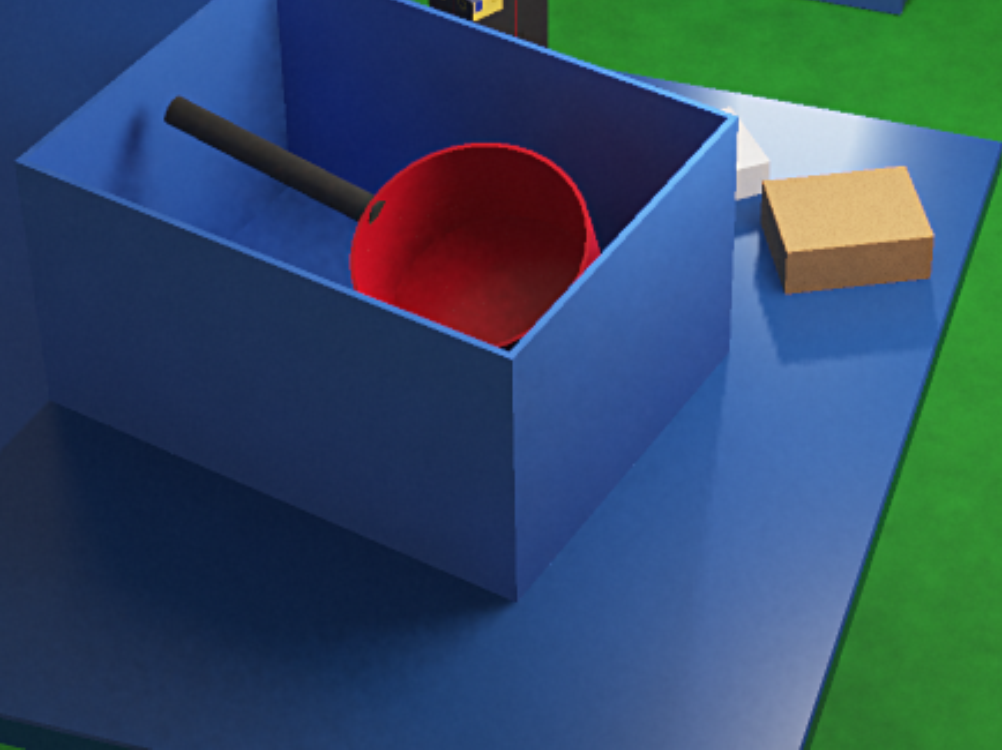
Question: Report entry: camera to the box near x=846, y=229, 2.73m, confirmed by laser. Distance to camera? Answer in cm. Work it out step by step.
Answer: Depth ≈ 273.0 cm (given)
There's nothing to calculate: the depth is 273.0 cm.
